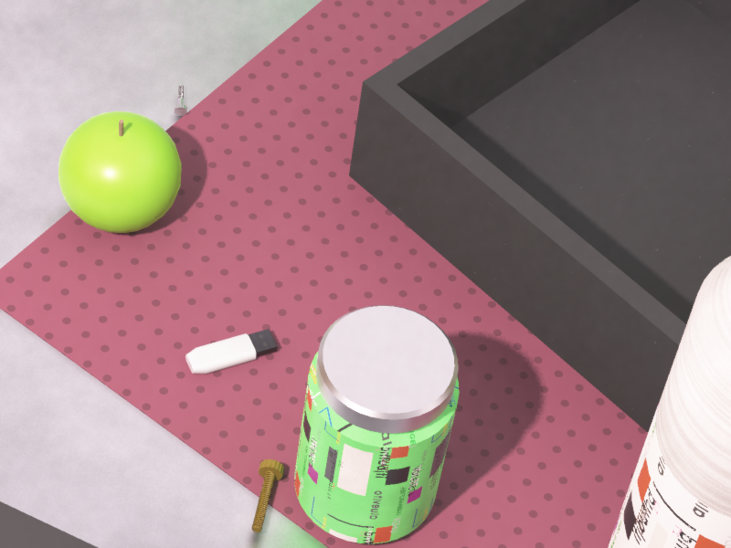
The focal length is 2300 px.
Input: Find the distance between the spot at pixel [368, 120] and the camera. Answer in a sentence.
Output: The distance from the camera to the spot at pixel [368, 120] is 120.4 cm.
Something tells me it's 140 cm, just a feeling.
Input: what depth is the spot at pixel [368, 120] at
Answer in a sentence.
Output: Along the camera's viewing axis, the spot at pixel [368, 120] is 120.4 cm out.
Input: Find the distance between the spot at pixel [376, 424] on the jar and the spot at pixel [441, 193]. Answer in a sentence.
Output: Measured in 3D, the distance from the spot at pixel [376, 424] on the jar to the spot at pixel [441, 193] is 20 cm.
